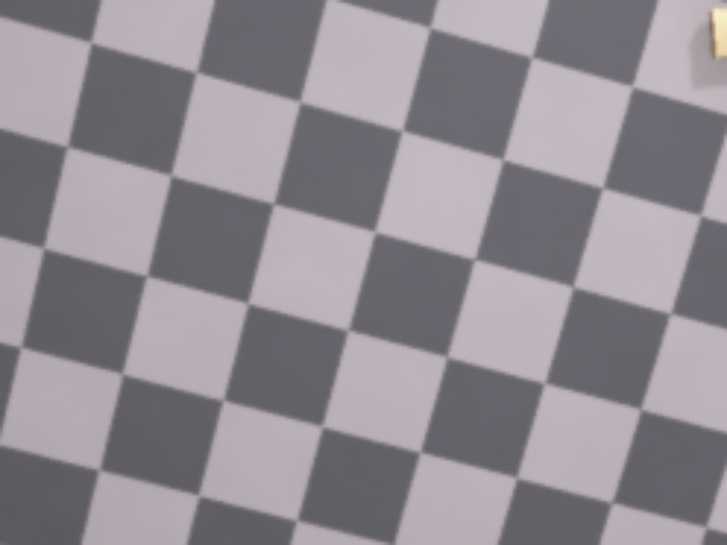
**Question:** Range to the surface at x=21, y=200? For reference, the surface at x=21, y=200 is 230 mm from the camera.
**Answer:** 230 mm

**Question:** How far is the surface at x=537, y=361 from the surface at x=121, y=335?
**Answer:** Approx. 92 mm

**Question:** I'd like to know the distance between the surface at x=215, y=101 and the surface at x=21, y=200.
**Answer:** Approx. 47 mm

